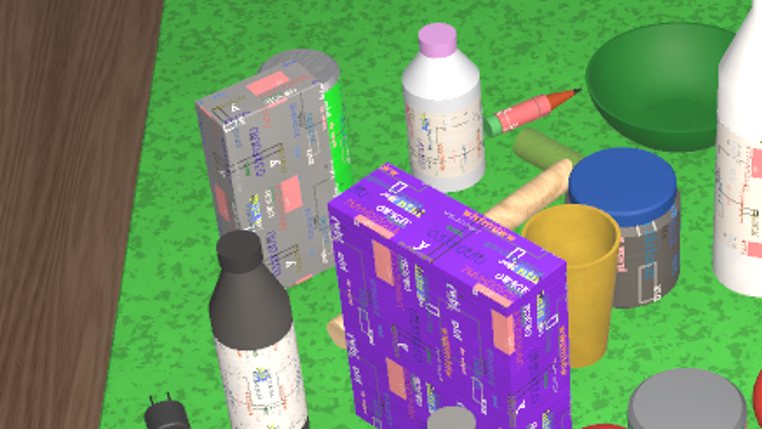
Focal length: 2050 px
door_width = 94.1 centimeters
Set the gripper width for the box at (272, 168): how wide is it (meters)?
0.09
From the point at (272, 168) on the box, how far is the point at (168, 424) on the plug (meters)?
0.21
